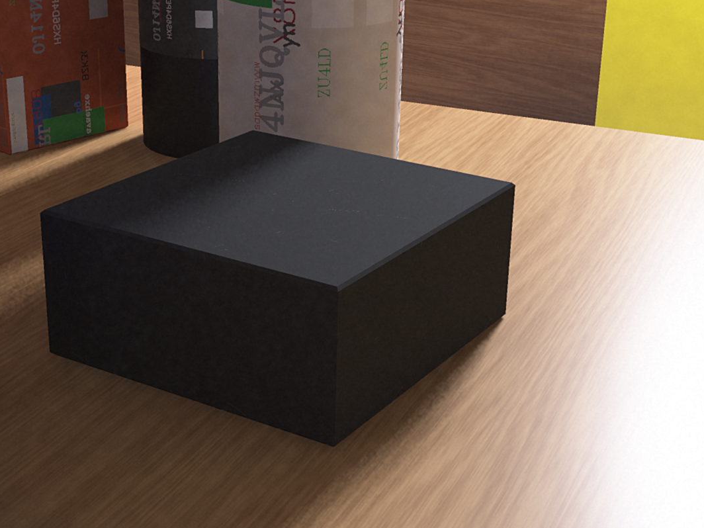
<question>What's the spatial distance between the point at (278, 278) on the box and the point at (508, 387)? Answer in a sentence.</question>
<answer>It's about 7.4cm.</answer>
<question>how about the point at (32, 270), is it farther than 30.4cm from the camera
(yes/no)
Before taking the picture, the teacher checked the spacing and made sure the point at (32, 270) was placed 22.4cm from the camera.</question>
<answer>no</answer>
